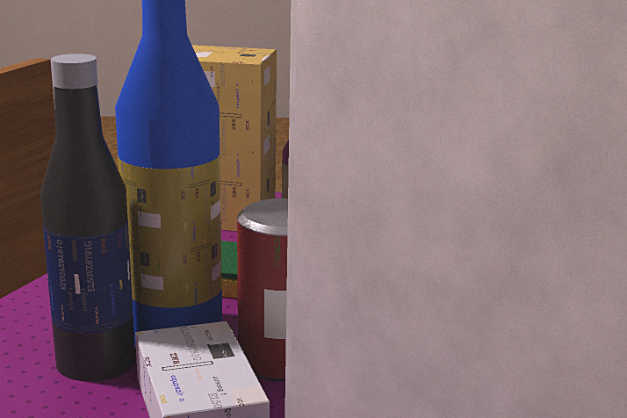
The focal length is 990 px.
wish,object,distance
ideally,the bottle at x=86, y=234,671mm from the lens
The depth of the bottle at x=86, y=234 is 682mm.
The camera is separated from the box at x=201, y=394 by 635mm.
